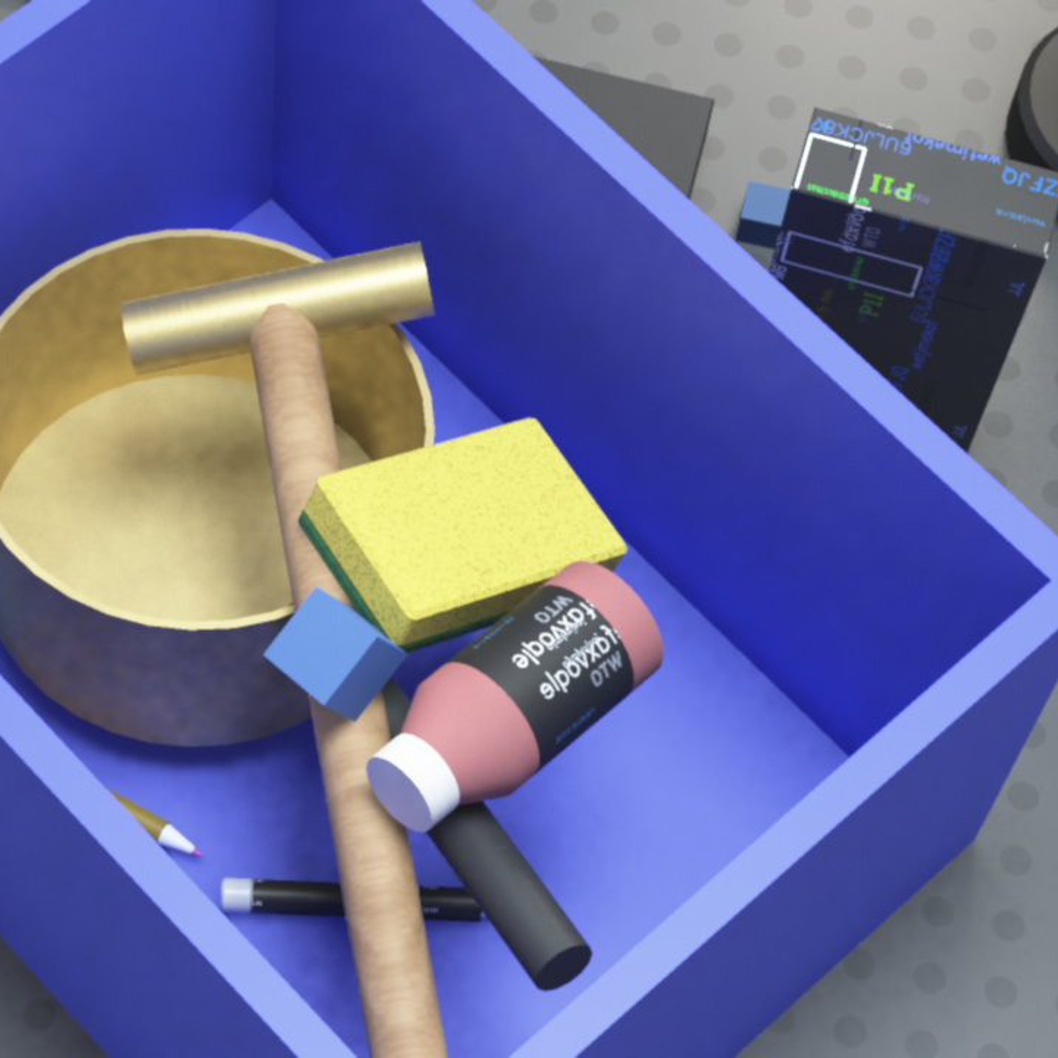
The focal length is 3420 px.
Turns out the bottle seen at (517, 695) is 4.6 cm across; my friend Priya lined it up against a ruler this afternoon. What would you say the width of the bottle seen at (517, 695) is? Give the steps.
Actual size = 4.6 cm (your figure)
No estimate is needed, so the answer is 4.6 cm.
